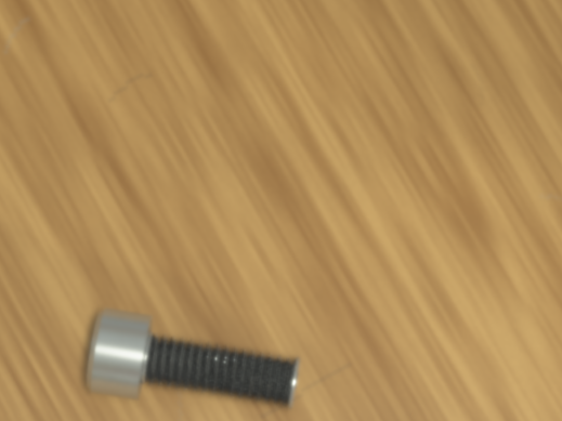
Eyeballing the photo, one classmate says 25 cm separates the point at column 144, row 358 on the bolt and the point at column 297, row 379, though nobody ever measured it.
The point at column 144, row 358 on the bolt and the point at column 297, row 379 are 3 cm apart.
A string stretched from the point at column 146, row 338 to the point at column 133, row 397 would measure 1 cm.
